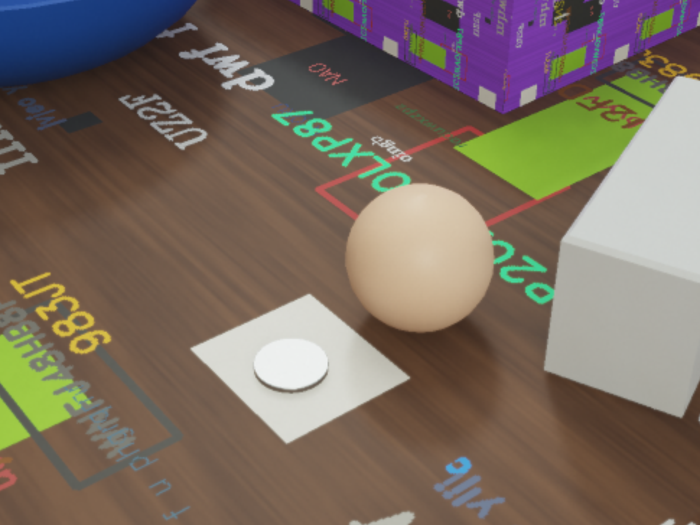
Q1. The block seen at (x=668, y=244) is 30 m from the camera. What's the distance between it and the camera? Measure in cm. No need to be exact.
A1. That 30 m doesn't fit this picture. I'd estimate 30 centimetres.

